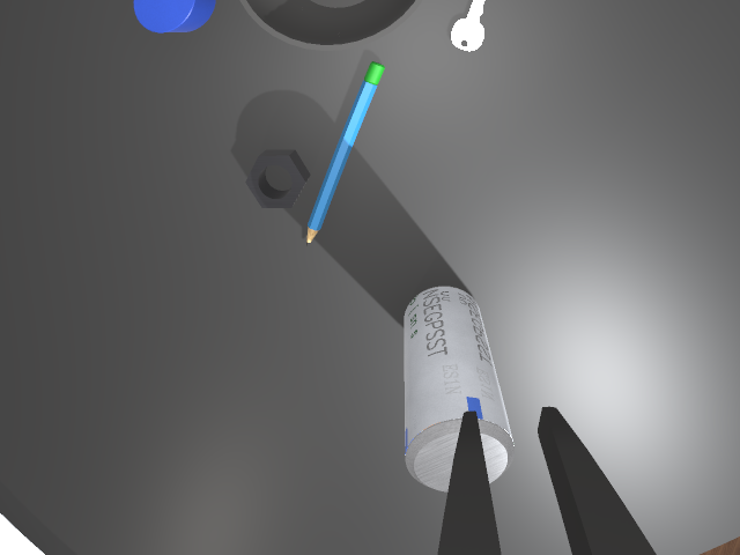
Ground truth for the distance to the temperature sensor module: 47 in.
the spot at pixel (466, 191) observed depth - 12 in
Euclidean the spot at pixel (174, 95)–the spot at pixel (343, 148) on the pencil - 5 in
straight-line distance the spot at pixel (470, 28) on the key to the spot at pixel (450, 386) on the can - 8 in
